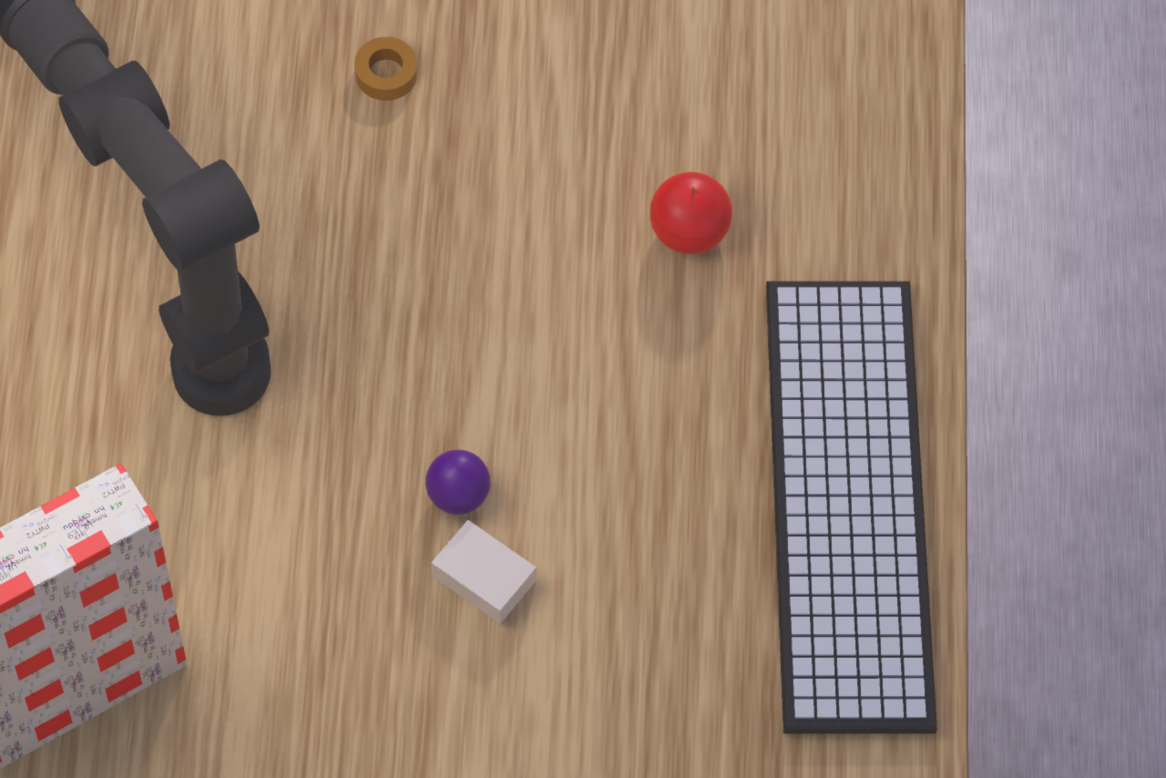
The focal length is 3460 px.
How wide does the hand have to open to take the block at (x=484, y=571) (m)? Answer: 0.08
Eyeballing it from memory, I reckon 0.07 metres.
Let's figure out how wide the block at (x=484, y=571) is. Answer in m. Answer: 0.08
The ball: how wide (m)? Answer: 0.06
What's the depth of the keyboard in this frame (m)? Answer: 3.03
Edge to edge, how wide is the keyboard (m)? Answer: 0.13
